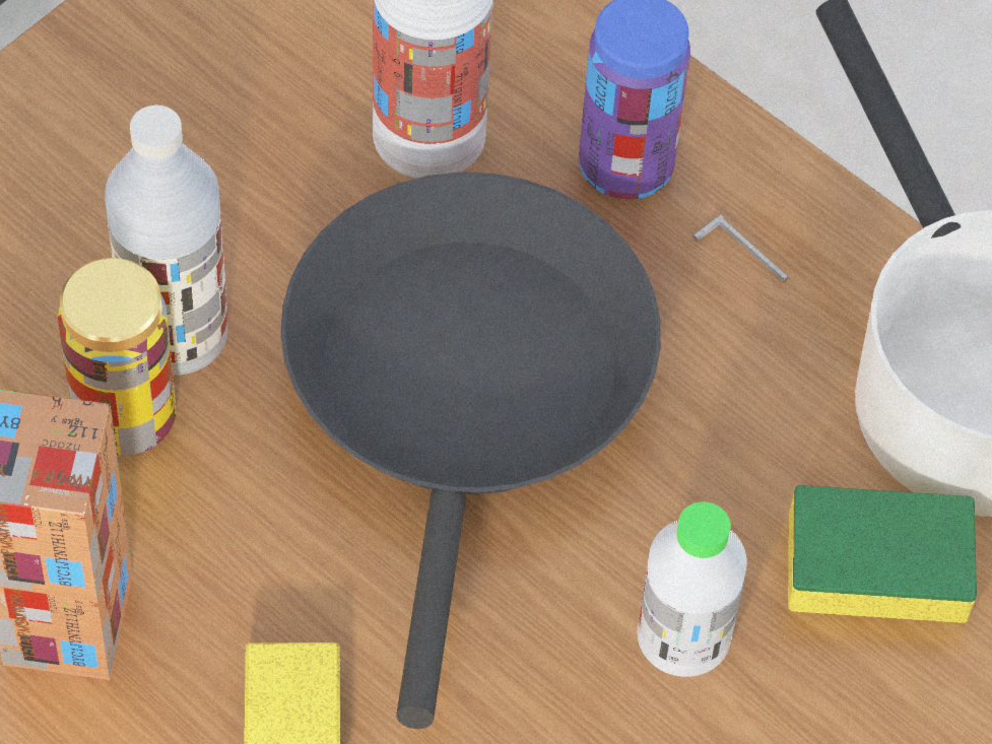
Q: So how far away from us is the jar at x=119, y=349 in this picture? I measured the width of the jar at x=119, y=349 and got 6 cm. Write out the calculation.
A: Real size ≈ 6.0 cm (as stated)
Edges: (64, 364), (169, 349)
Size in the image = √((169 - 64)² + (364 - 349)²) = 106 px
Focal length ≈ 3210 px
Distance from the camera = focal length × real size / size in the image = 3210 × 6.0 / 106 = 181.7 cm
